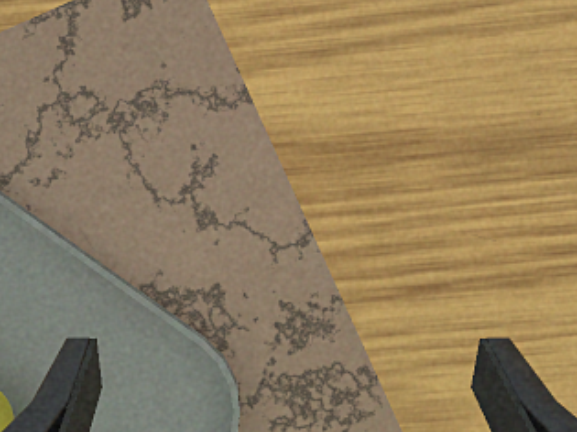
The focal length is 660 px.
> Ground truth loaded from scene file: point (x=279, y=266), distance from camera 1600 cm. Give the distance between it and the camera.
It looks closer to 34.3 cm, so I'd double-check that 1600 cm.
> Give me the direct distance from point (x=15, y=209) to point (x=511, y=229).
25.4 cm
